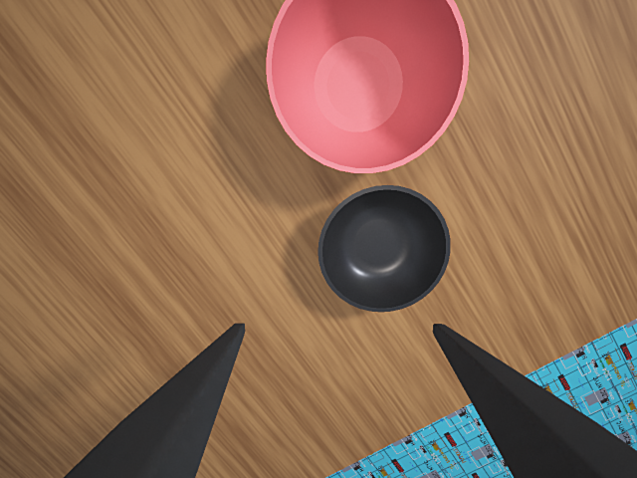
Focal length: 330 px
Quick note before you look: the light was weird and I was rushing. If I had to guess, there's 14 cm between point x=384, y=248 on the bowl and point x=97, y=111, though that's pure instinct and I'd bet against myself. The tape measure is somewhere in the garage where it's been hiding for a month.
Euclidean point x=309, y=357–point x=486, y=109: 23.2 cm
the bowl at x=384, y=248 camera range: 25.1 cm
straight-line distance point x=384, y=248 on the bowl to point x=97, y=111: 22.7 cm
